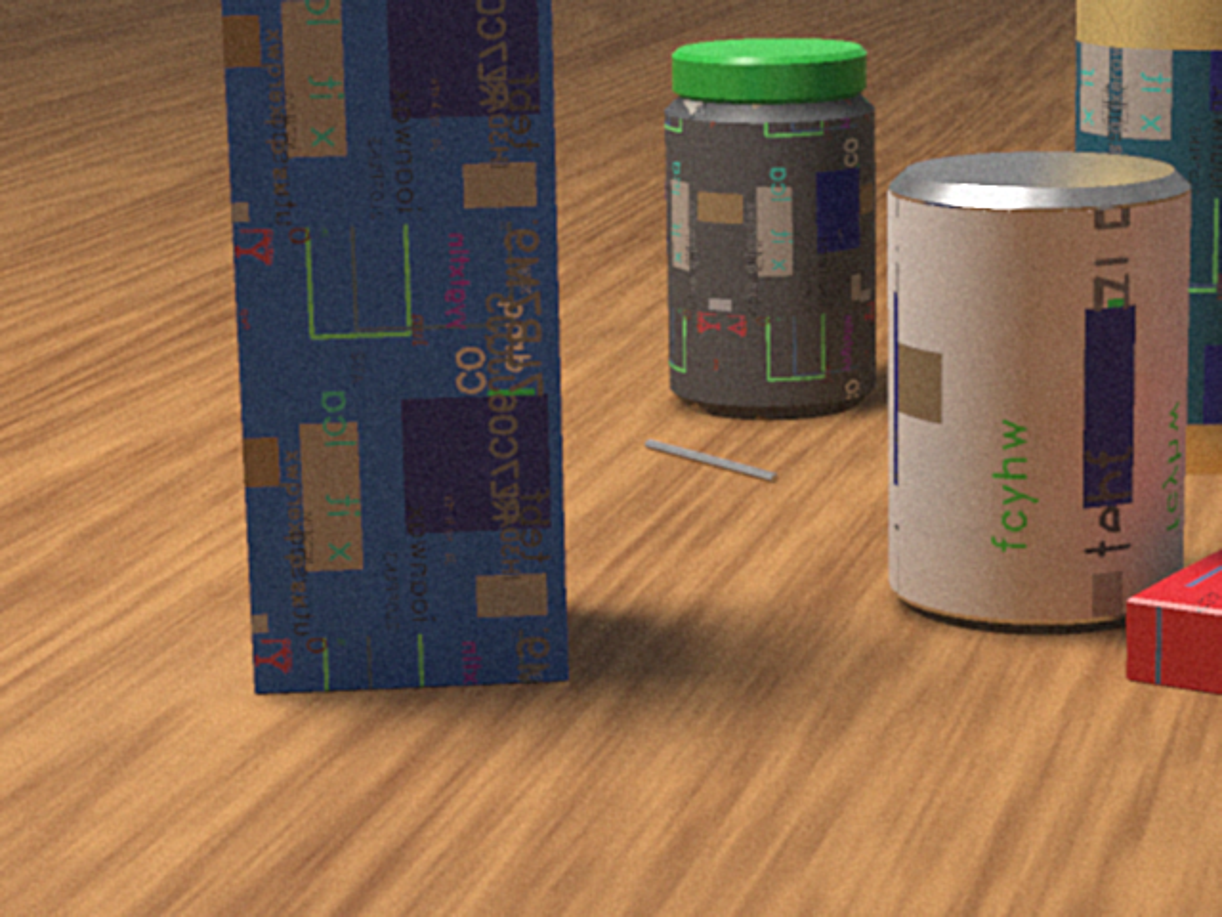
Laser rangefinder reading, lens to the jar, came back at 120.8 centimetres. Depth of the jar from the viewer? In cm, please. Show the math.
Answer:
Depth = 120.8 cm, as given
There's nothing to calculate: the depth is 120.8 cm.
